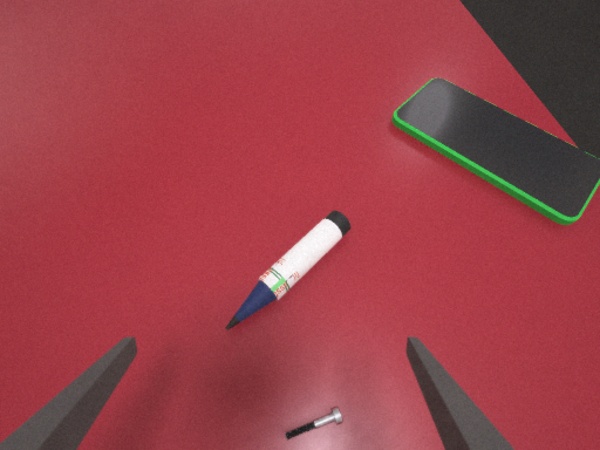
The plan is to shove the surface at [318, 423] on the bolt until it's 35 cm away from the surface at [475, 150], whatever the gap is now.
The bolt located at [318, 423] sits 16 cm from the camera.
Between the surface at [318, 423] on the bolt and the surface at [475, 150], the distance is 21 cm.
